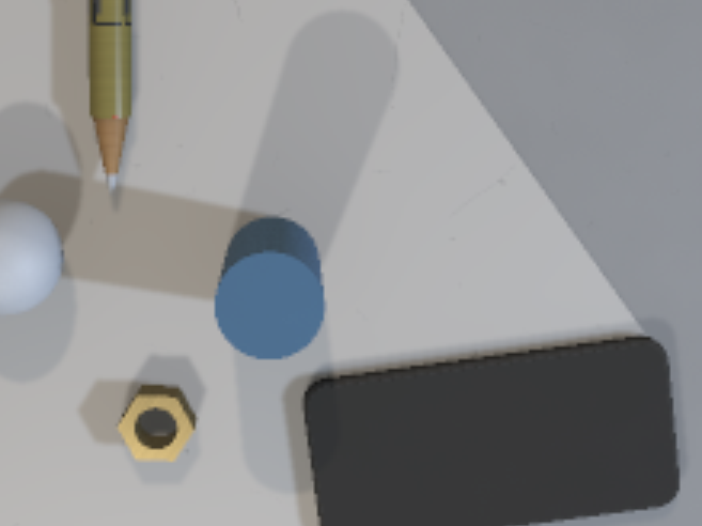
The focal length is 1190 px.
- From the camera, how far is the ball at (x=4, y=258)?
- 0.414 m
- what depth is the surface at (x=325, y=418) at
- 0.468 m
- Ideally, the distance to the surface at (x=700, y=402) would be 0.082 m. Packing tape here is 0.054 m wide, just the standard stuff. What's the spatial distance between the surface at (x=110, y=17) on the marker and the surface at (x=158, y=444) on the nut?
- 0.166 m
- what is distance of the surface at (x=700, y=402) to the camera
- 0.484 m
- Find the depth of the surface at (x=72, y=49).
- 0.441 m
